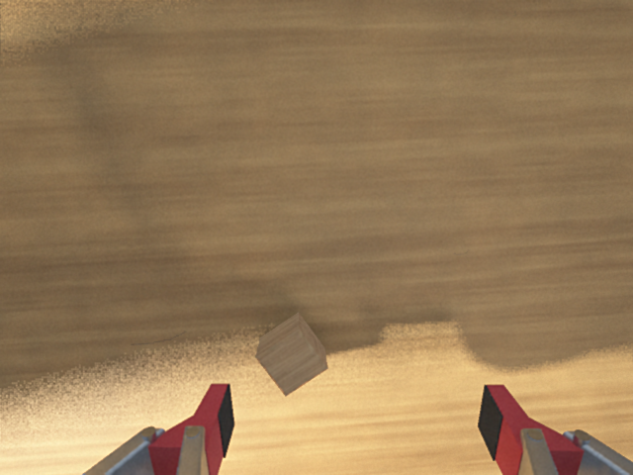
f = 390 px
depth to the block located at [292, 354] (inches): 6.7
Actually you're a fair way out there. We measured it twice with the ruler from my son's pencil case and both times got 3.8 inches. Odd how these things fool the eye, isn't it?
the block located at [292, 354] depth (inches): 3.8
